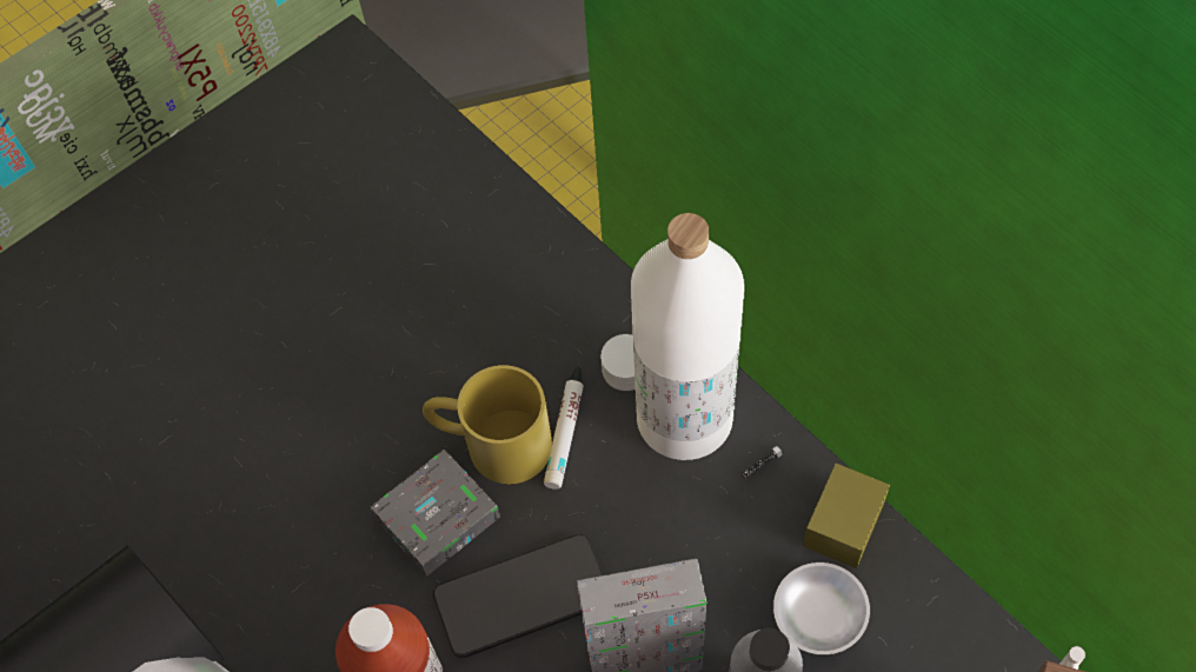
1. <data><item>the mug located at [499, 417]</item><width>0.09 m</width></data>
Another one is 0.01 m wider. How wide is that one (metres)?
0.1 m
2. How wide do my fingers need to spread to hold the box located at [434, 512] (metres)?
0.08 m
